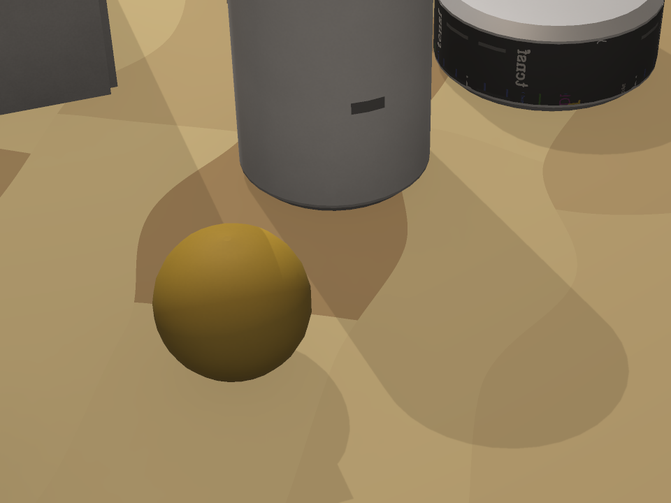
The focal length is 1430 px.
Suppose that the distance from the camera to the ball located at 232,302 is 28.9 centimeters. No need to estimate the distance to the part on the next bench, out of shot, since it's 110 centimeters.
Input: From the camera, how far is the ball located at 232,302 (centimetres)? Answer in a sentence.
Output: That's 28.9 centimeters.
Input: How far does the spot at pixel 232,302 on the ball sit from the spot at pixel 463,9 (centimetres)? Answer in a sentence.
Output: I get 14 centimeters.
